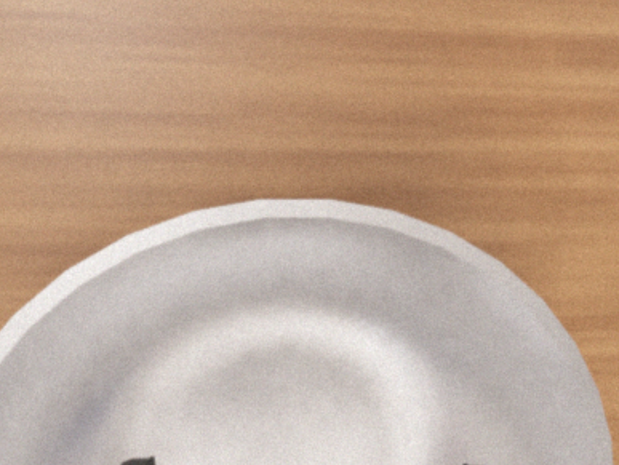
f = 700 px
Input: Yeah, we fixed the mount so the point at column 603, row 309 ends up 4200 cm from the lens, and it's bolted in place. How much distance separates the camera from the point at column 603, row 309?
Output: 4200 cm can't be right. It looks like about 16.8 cm.
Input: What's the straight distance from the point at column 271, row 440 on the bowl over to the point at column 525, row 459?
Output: About 5.7 cm apart.
